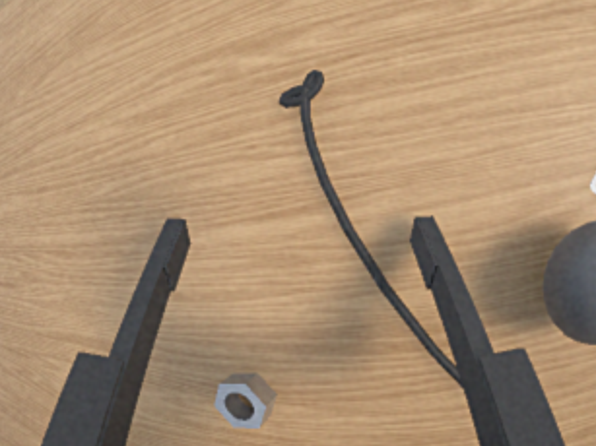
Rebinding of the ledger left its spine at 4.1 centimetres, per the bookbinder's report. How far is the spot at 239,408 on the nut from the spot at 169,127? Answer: About 19.1 centimetres
